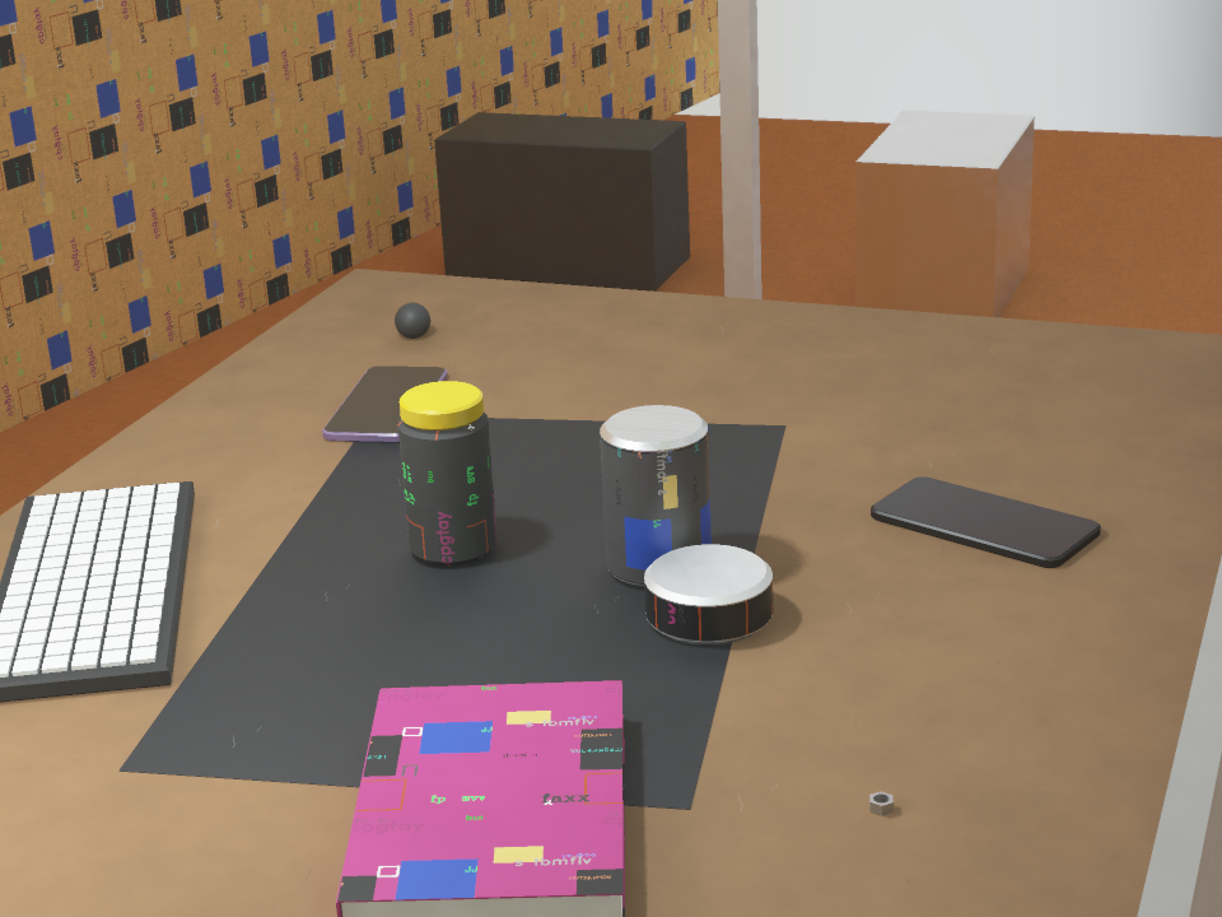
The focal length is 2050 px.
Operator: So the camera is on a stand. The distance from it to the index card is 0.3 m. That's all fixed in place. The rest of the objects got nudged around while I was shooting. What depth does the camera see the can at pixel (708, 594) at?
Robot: 1.33 m
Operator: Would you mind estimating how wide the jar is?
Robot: 0.06 m
